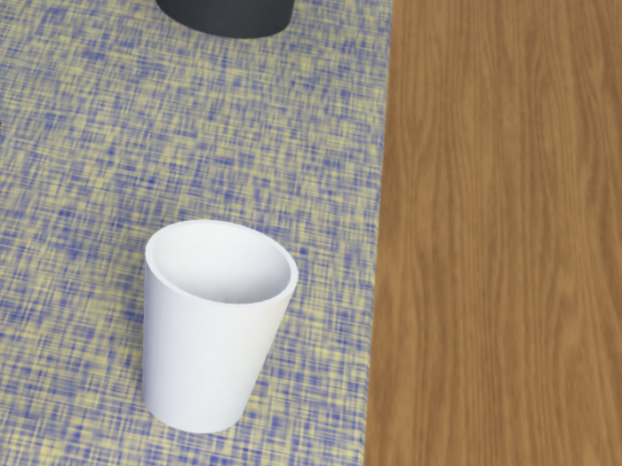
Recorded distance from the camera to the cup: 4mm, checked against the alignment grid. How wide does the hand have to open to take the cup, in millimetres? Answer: 57mm wide.
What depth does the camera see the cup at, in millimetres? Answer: It looks closer to 739mm, so I'd double-check that 4mm.
